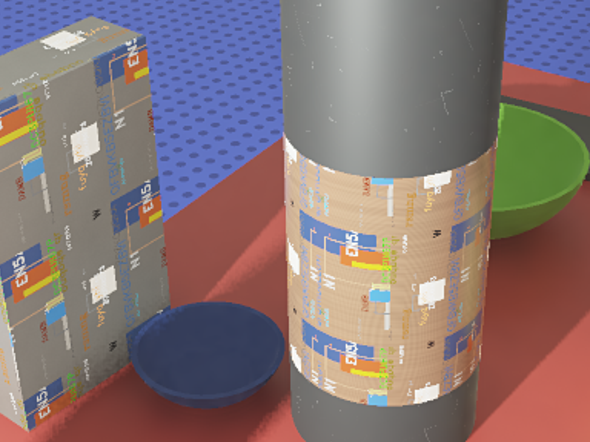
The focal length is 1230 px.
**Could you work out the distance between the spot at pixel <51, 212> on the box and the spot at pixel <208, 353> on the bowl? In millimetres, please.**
125 millimeters

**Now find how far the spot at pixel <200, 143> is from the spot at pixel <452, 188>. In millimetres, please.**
2102 millimeters

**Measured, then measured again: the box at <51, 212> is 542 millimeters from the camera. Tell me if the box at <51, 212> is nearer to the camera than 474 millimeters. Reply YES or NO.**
NO

